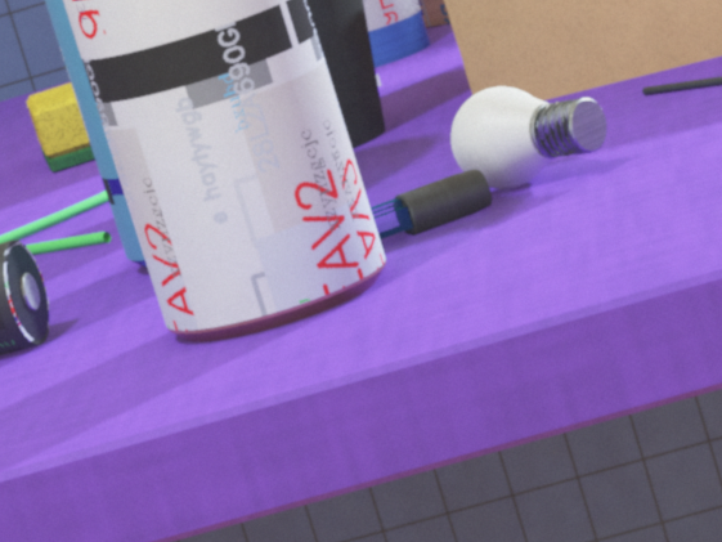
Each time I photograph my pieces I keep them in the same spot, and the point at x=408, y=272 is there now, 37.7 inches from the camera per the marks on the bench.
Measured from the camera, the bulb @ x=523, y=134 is 39.9 inches away.
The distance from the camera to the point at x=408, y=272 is 37.7 inches.
